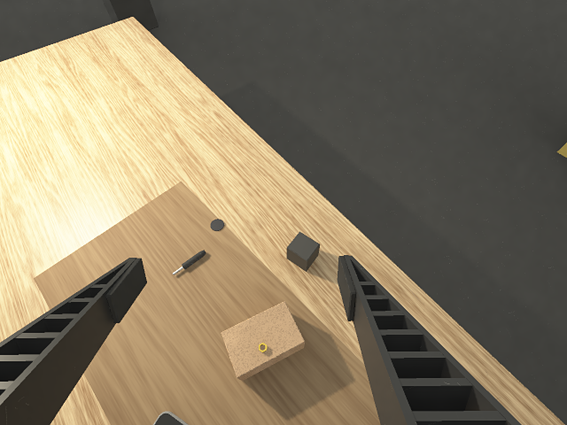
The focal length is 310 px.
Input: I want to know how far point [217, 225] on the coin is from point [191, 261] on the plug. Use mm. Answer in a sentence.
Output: The distance is about 76 millimetres.
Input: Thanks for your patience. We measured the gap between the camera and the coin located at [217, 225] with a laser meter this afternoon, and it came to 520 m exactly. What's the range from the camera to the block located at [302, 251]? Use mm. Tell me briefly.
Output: About 447 millimetres.
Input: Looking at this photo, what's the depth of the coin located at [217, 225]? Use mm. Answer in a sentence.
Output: I think there's been a mix-up: it looks like 519 millimetres, not 520 m.
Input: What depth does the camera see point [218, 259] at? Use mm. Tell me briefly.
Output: Around 487 millimetres.
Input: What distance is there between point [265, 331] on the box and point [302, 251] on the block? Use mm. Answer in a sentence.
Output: It's about 123 millimetres.
